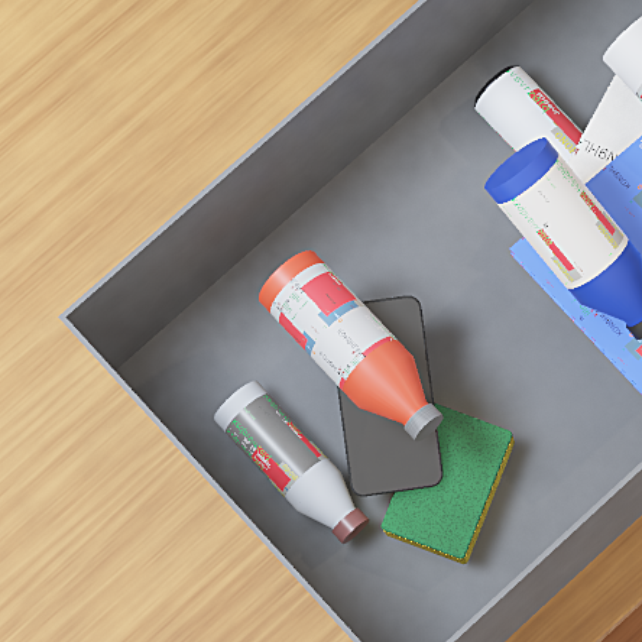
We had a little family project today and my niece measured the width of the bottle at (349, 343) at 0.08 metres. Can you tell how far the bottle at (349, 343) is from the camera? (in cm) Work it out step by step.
Physical size: about 8.0 cm, as given
Endpoints: (329, 374), (382, 325)
Size in pixels = sqrt((382 - 329)^2 + (374 - 325)^2) = 72 px
Focal length: about 3120 px
Depth = focal length * physical size / size in pixels = 3120 * 8.0 / 72 = 346.7 cm
